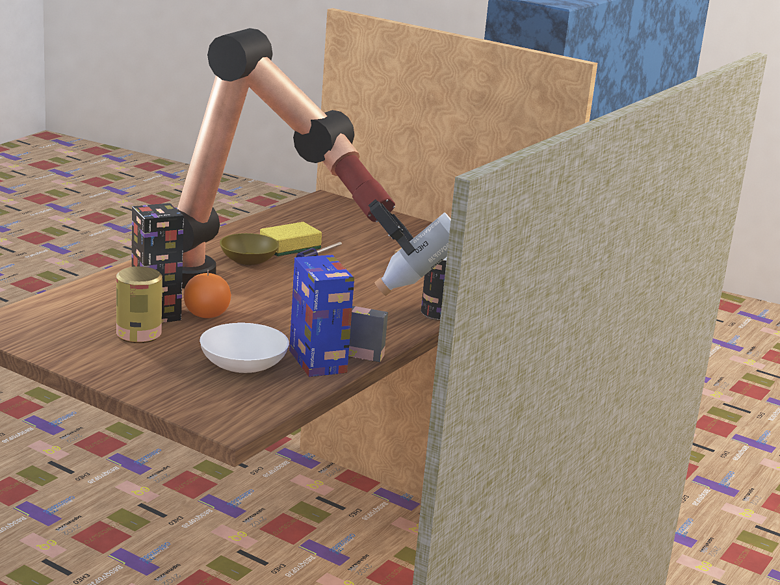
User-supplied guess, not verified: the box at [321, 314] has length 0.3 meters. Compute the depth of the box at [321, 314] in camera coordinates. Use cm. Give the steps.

Actual span: about 19.2 cm
Edges: (318, 375), (325, 255)
Apparent span = sqrt((325 - 318)^2 + (375 - 255)^2) = 120 px
Focal length: about 1320 px
Distance = focal length * actual span / apparent span = 1320 * 19.2 / 120 = 211.2 cm
